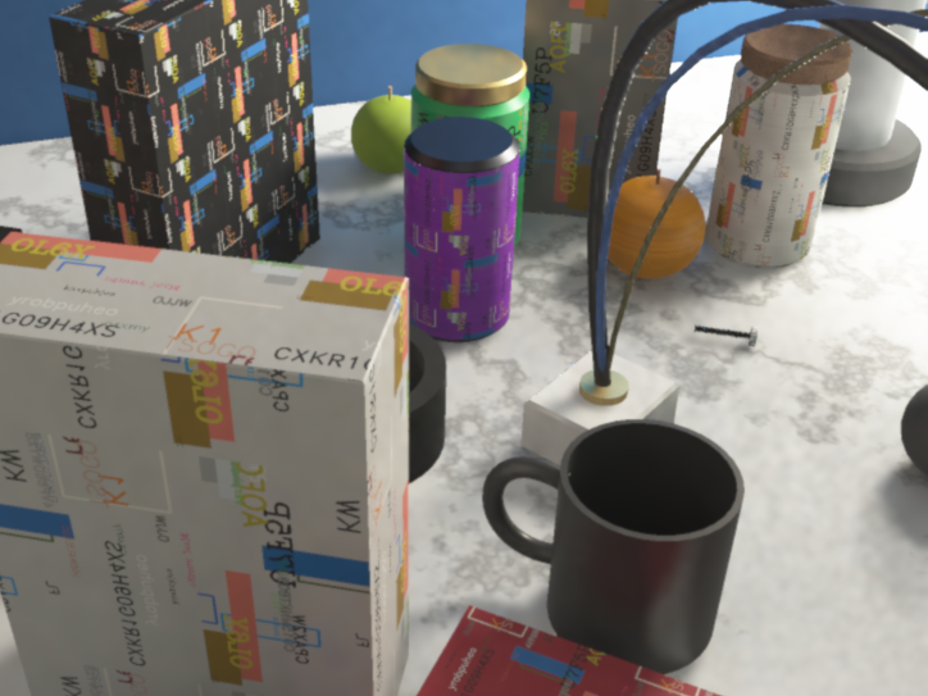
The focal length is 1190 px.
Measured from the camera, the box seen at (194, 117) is 65.6 cm away.
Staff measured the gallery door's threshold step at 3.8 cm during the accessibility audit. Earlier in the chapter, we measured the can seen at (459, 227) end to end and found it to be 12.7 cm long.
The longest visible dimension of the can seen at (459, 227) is 12.7 cm.
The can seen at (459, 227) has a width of 6.1 cm.
